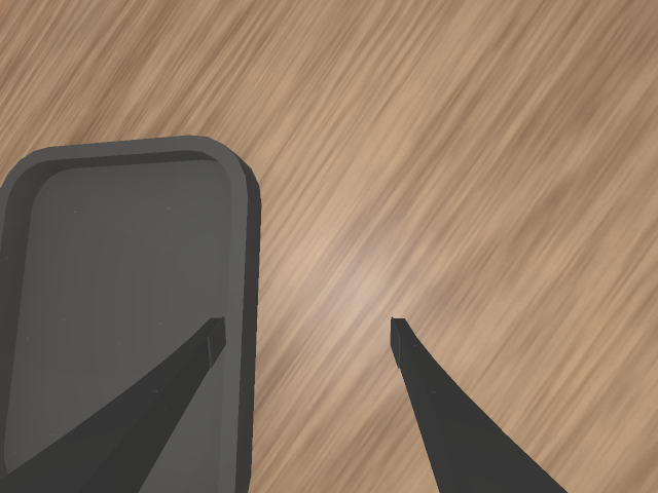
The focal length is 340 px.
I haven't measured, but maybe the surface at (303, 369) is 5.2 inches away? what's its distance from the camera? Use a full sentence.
Measured from the camera, the surface at (303, 369) is 6.4 inches away.

